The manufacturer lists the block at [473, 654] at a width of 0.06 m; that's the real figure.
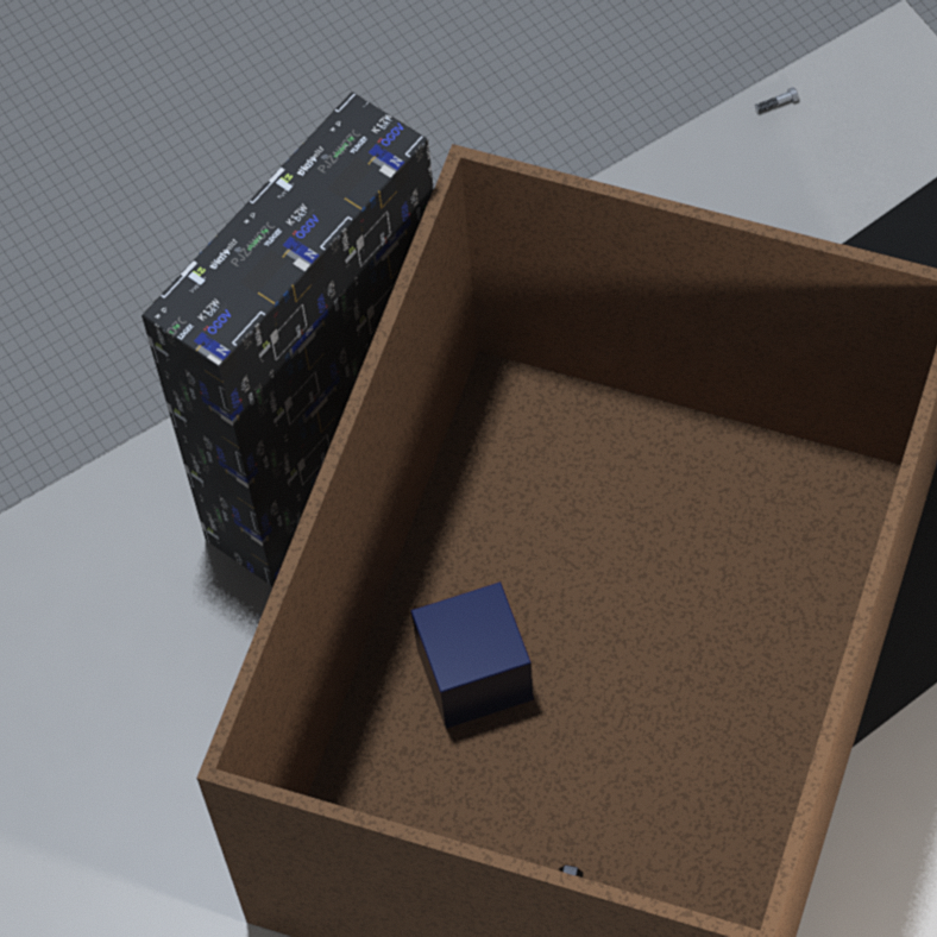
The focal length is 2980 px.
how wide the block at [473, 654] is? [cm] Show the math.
Physical size = 6.0 cm (from the question)
There's nothing to calculate: the width is 6.0 cm.
